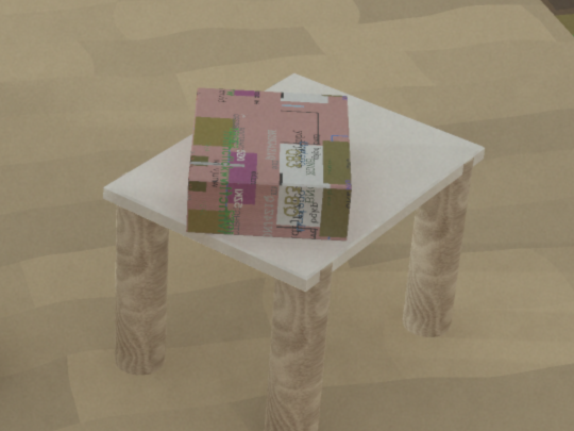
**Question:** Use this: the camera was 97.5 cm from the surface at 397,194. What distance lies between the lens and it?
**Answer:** 97.5 cm

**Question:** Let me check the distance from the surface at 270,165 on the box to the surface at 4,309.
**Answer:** 22.9 cm

